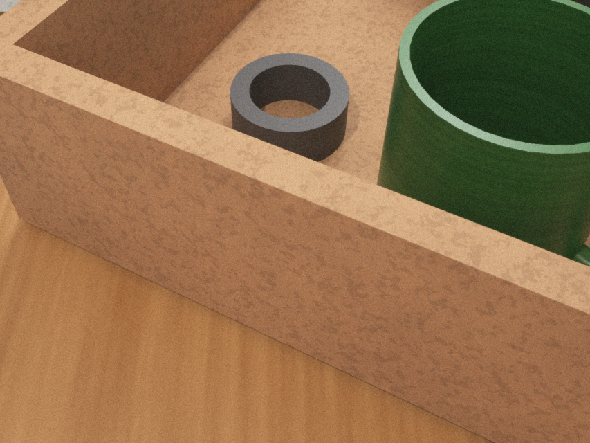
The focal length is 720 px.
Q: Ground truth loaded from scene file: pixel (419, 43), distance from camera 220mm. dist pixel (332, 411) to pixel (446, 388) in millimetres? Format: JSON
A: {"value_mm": 38}
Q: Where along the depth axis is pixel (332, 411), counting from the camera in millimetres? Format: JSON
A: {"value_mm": 224}
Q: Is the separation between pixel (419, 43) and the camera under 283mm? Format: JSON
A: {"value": true}
